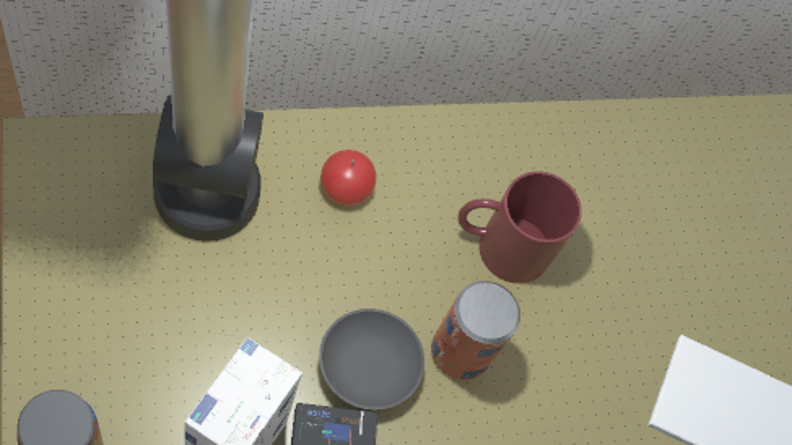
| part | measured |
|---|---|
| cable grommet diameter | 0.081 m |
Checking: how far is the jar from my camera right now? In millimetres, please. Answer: ~972 mm
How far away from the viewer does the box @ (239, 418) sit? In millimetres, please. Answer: ~975 mm
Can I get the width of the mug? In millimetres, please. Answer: ~122 mm
